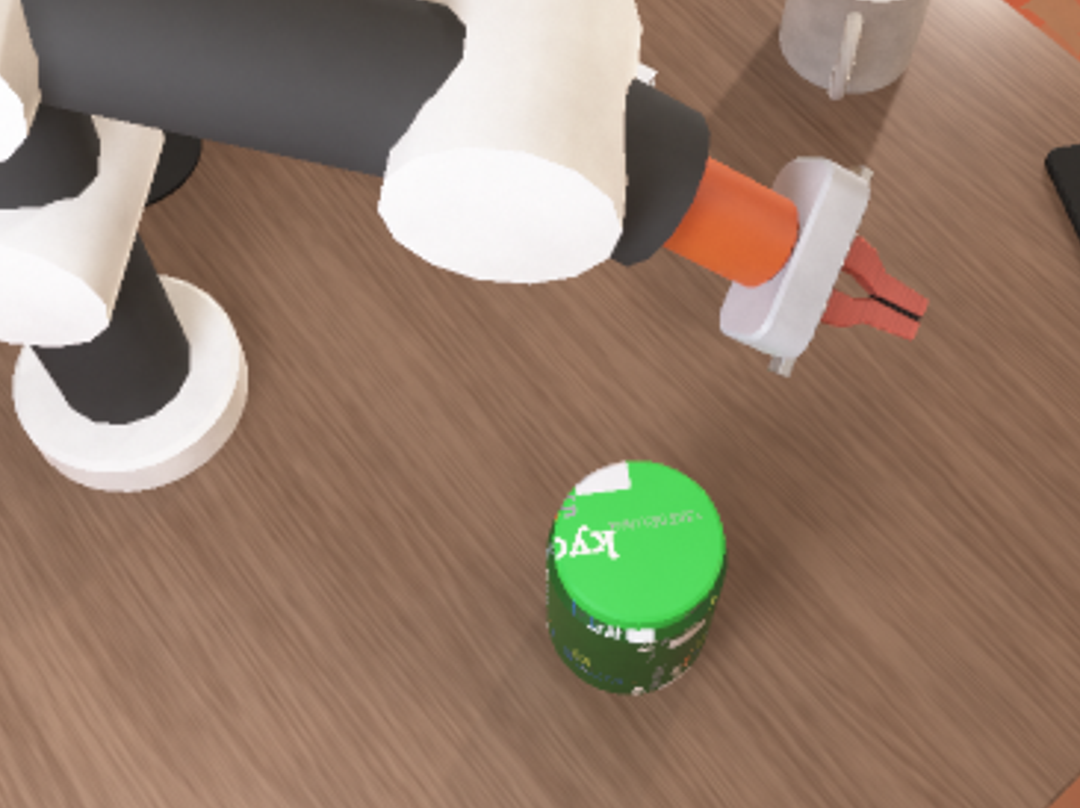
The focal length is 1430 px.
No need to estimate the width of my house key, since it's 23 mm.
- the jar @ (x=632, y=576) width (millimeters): 81
